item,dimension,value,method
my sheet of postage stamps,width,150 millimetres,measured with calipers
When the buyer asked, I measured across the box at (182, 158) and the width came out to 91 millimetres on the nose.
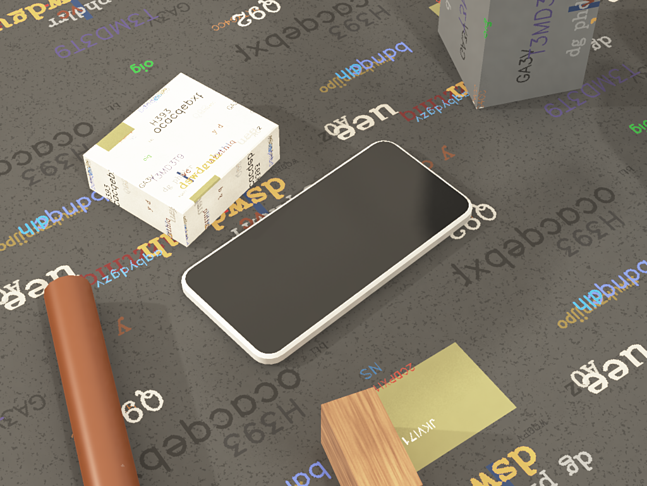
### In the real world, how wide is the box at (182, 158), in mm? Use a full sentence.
The box at (182, 158) measures 91 millimetres across.

